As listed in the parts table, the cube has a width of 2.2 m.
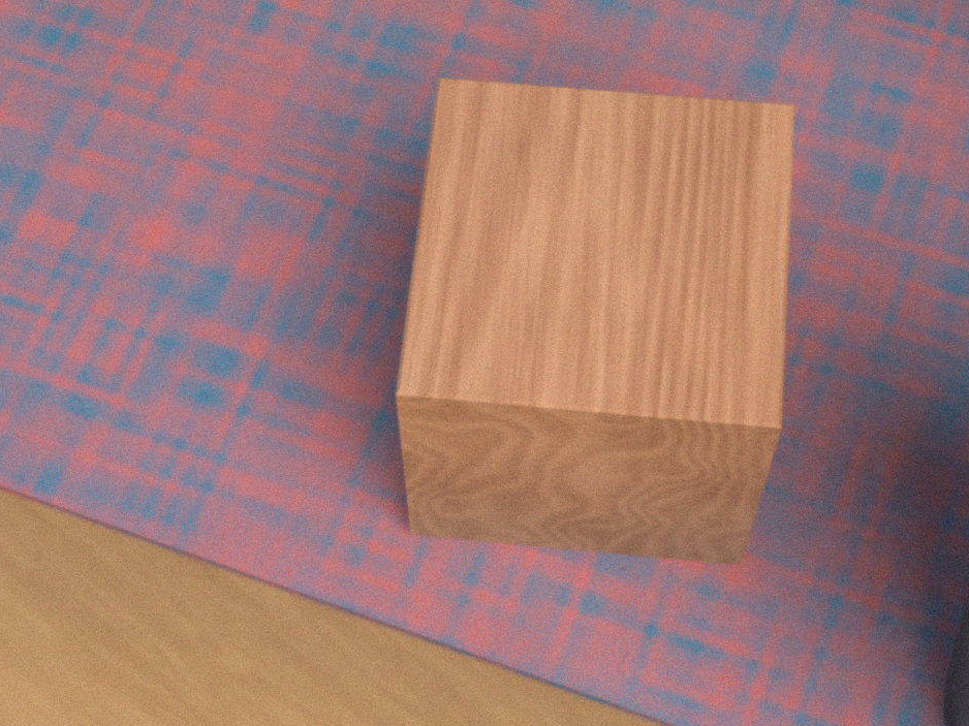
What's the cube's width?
That 2.2 m doesn't fit this picture. I'd estimate 2.2 inches.
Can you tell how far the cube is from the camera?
11.8 inches.
